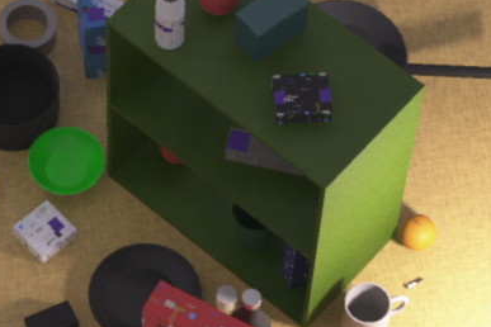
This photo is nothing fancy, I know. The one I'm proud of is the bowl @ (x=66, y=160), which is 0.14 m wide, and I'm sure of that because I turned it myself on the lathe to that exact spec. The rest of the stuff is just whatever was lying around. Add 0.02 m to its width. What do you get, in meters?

0.16

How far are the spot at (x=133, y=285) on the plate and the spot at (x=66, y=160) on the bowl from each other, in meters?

0.29

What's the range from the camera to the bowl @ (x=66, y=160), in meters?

4.96

